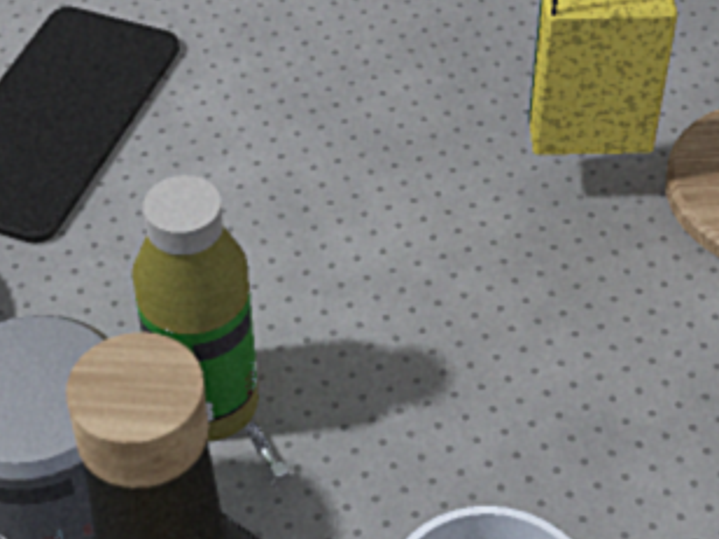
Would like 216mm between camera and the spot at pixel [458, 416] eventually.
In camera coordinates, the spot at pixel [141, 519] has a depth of 375mm.
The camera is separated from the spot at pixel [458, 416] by 725mm.
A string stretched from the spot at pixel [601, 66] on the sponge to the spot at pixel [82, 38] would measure 293mm.
